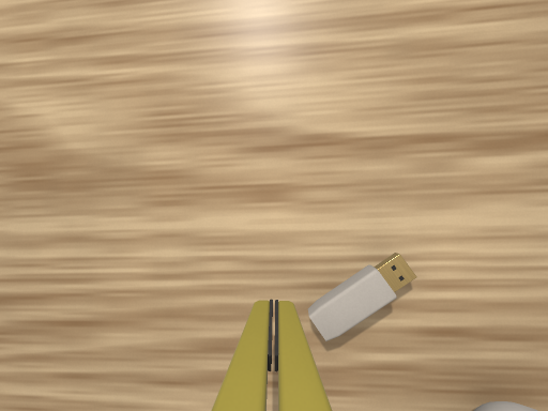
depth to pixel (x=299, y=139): 0.11 meters
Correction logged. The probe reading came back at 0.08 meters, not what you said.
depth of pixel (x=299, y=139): 0.08 meters
